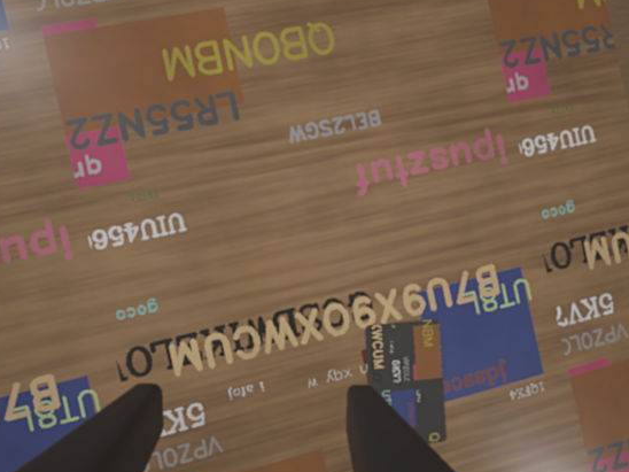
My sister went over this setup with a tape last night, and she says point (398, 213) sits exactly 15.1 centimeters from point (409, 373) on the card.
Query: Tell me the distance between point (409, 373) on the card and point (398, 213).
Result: 15.1 centimeters
